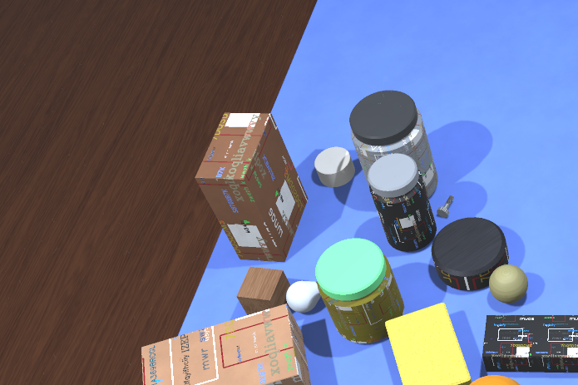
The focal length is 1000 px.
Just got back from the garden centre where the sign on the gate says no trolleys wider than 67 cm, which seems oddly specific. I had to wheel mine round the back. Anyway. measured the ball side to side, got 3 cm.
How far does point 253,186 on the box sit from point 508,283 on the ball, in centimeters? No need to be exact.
22
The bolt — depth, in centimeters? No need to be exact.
87
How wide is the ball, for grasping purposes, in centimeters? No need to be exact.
3
